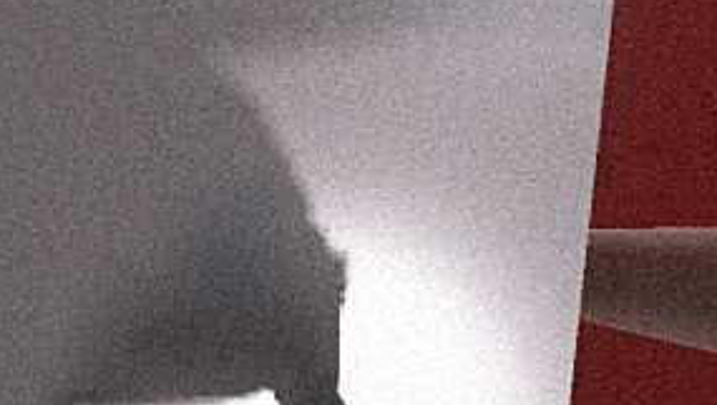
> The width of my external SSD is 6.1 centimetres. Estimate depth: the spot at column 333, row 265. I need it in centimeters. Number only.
14
